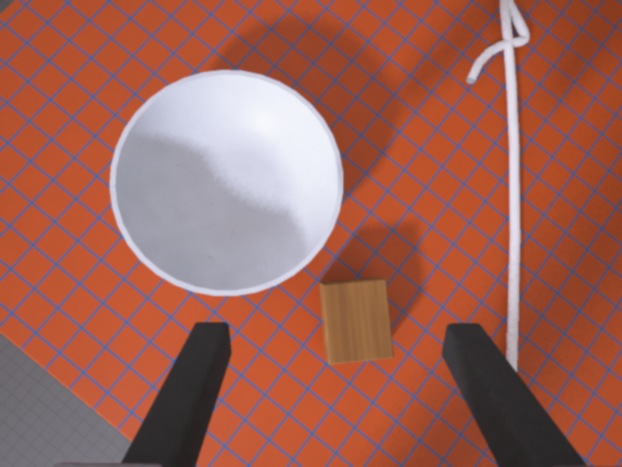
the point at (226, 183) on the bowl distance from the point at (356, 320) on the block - 12 cm
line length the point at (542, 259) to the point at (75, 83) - 34.2 cm
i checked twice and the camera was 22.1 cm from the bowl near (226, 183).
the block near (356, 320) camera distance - 19.8 cm
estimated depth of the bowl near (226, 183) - 22.1 cm
